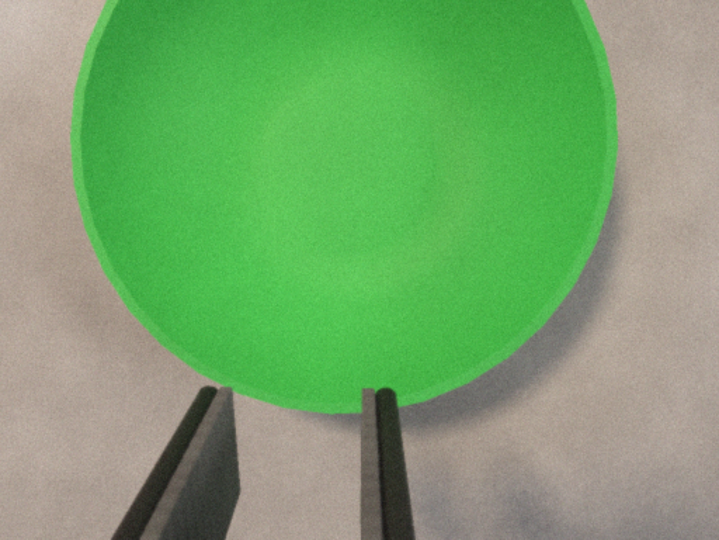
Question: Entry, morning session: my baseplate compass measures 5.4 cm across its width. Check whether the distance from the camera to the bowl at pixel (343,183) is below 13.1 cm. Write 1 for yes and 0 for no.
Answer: 0

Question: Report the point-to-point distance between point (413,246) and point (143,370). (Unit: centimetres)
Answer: 11.2 cm.

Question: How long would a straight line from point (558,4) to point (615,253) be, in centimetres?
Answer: 8.6 cm.

